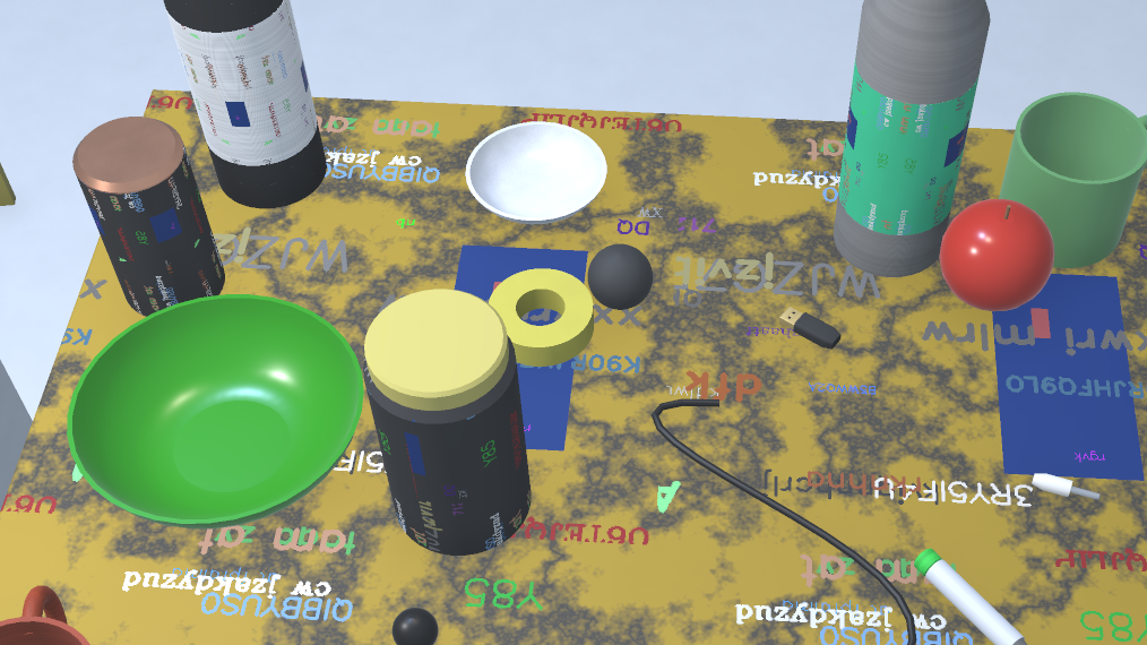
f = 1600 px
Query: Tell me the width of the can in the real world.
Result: 64 mm
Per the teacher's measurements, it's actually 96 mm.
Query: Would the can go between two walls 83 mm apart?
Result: No
